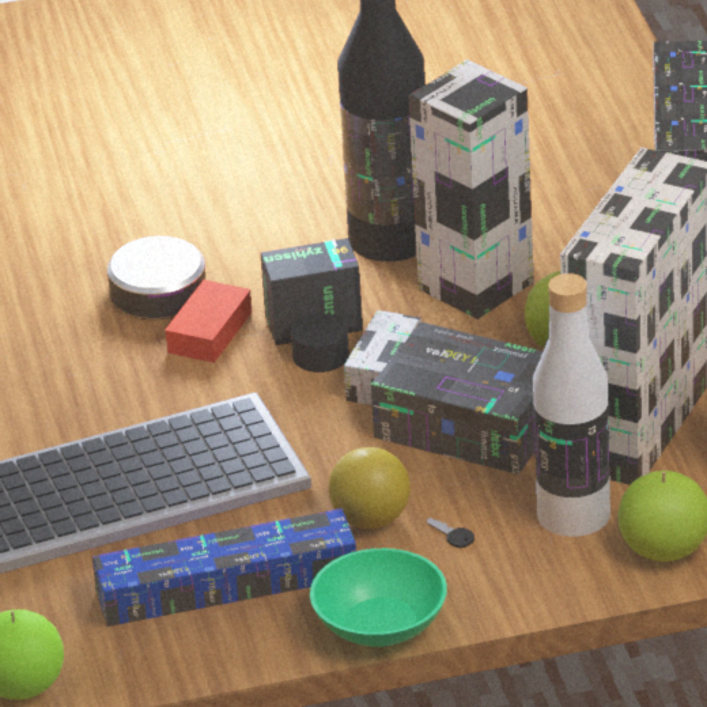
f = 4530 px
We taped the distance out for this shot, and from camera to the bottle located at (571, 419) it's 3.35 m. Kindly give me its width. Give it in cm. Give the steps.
Distance ≈ 335.0 cm (as stated)
Opposite edges: (535, 406), (607, 403)
Apparent size = √((607 - 535)² + (406 - 403)²) = 72 px
Actual size = distance · apparent size / focal length = 335.0 · 72 / 4530 = 5.3 cm
